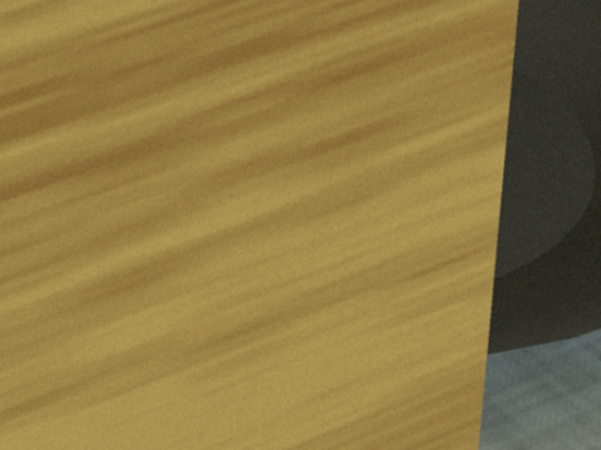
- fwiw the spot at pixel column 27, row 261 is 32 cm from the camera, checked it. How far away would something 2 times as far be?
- 64 cm
